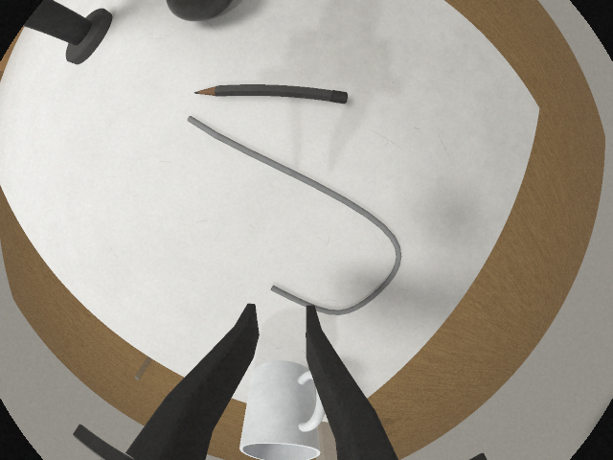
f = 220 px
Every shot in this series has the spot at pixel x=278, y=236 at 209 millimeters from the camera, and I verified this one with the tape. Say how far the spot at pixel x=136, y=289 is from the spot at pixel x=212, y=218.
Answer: 162 millimeters.
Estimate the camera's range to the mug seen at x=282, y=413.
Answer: 172 millimeters.
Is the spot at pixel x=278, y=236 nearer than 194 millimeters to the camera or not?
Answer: No.
